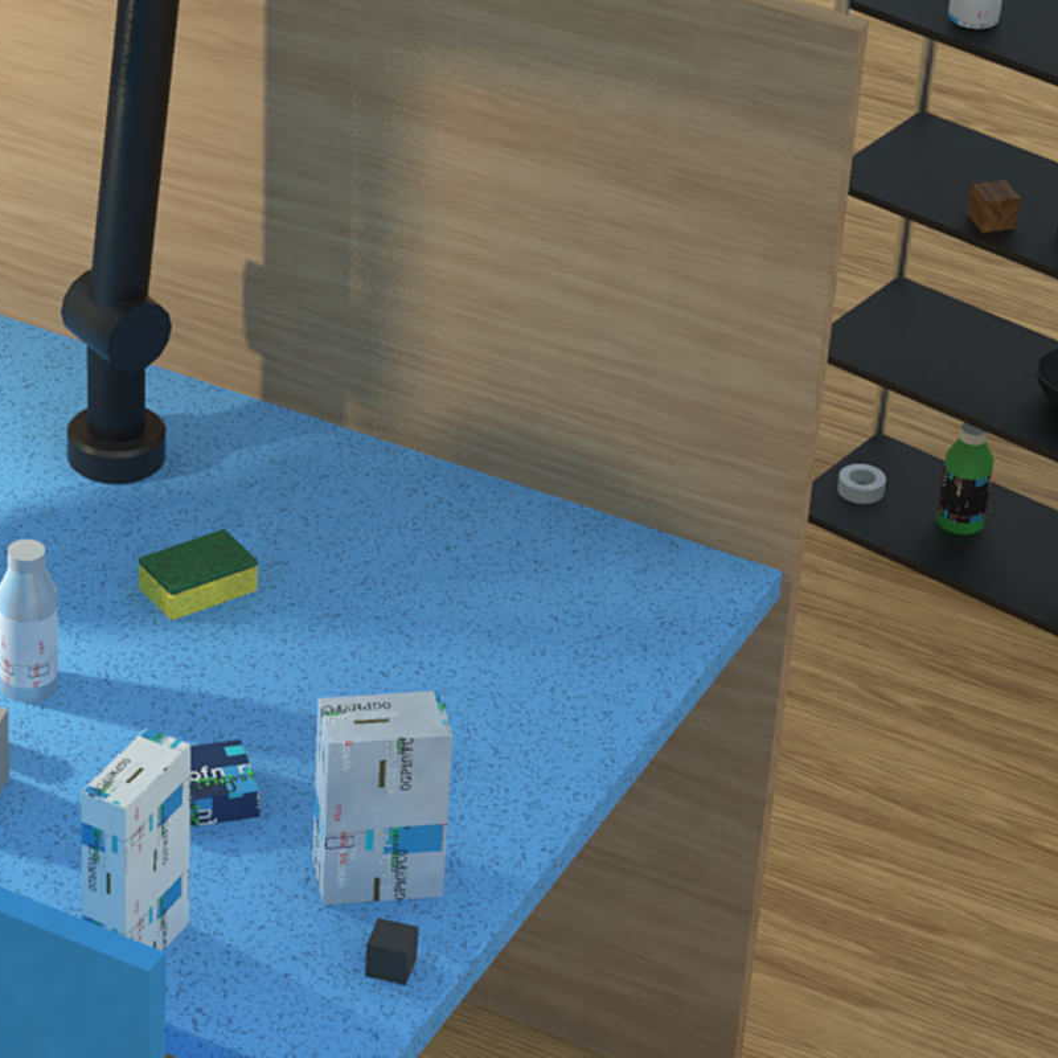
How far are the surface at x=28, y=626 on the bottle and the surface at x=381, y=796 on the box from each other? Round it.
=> 0.4 m.
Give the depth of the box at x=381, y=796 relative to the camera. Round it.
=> 2.9 m.
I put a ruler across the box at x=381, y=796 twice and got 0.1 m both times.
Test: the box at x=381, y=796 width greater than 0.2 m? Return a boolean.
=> False
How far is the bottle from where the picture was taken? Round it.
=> 3.1 m.
